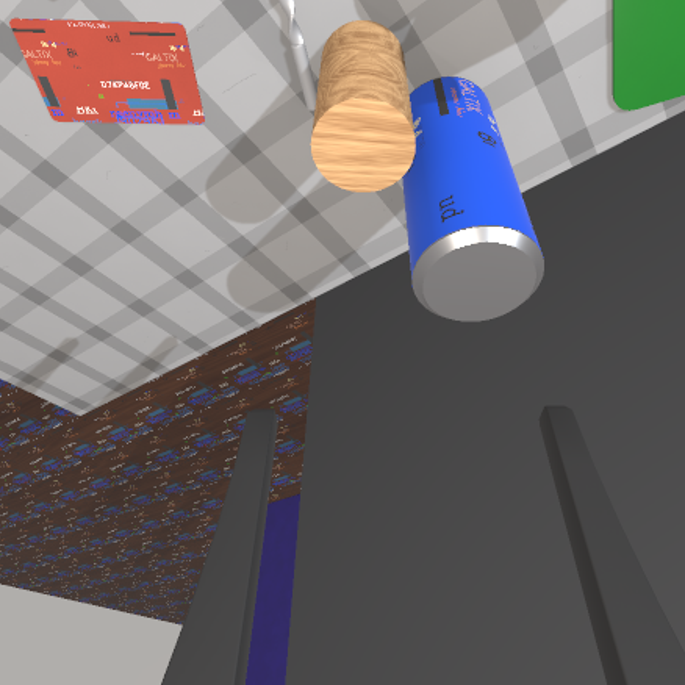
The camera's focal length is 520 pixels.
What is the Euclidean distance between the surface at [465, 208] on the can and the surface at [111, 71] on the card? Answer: 208 mm
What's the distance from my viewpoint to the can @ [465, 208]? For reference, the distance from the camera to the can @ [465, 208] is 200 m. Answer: I think there's been a mix-up: it looks like 195 mm, not 200 m.
